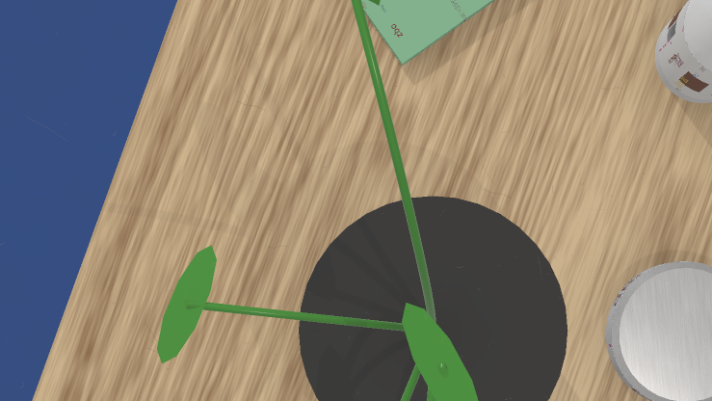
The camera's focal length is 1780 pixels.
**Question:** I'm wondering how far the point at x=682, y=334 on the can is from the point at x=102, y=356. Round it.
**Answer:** 34cm

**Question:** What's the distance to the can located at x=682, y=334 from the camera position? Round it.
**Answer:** 102cm

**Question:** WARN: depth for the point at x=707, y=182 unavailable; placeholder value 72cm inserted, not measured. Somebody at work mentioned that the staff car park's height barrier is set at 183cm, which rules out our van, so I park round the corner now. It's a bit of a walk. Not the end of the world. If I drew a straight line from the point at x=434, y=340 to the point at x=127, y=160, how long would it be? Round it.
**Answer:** 40cm

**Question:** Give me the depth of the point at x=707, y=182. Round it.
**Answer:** 106cm

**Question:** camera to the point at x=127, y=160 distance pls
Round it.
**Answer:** 107cm

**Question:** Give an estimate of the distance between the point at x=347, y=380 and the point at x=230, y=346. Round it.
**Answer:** 15cm

